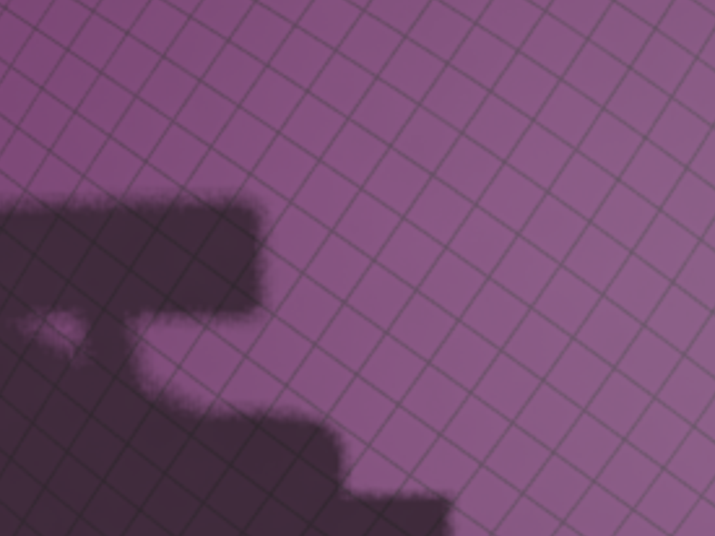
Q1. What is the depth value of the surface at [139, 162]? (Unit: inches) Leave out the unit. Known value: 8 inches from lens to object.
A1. 8

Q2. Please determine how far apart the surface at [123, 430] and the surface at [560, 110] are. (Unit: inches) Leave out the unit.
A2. 4.8

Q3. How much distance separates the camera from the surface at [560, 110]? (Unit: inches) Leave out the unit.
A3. 7.6

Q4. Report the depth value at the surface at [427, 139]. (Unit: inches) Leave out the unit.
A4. 7.7

